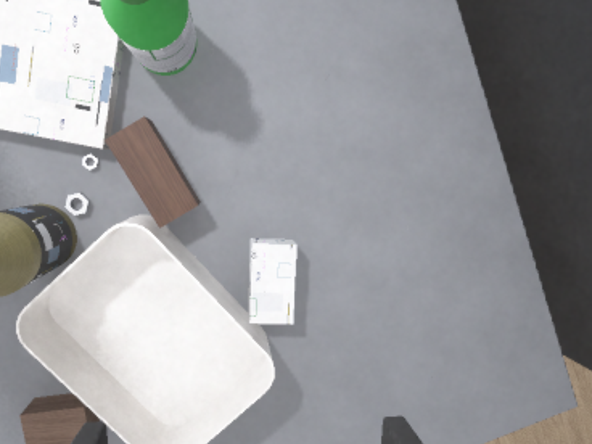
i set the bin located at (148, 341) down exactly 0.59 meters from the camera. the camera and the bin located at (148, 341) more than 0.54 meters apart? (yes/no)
yes
